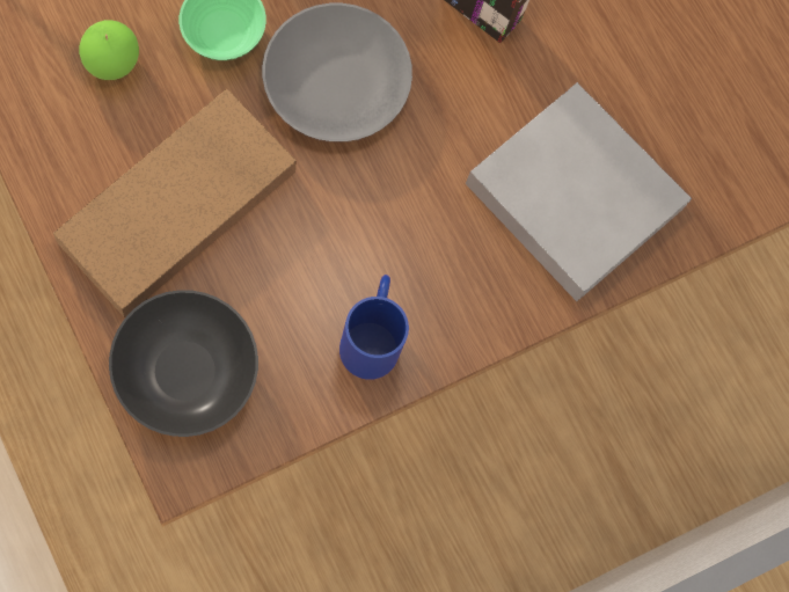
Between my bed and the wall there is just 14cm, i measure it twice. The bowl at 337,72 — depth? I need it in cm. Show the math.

True size ≈ 17.0 cm
Edges: (263, 72), (411, 72)
Size in the image = 411 − 263 = 148 px
Focal length ≈ 1580 px
Depth = focal length × true size ÷ size in the image = 1580 × 17.0 ÷ 148 = 181.5 cm
